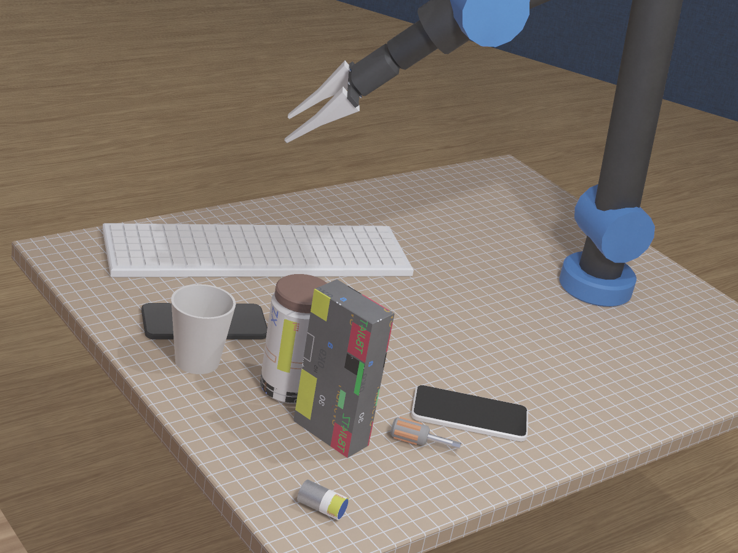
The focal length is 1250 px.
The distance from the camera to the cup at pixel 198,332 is 1.5m.
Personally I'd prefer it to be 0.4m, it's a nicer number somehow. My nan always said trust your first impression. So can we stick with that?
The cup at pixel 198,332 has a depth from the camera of 1.5m.
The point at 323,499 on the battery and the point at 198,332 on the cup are 0.28m apart.
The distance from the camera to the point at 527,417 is 1.56m.
